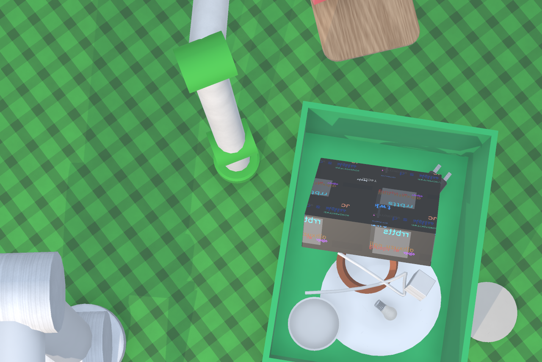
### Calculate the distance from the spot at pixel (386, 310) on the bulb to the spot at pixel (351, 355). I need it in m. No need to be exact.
Approximately 0.1 meters.

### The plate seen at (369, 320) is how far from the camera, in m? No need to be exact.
I'd estimate 1.8 meters.

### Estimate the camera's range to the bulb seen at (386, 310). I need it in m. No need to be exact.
I'd estimate 1.8 meters.

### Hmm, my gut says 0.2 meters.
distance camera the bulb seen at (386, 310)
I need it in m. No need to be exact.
Looks like 1.8 meters.

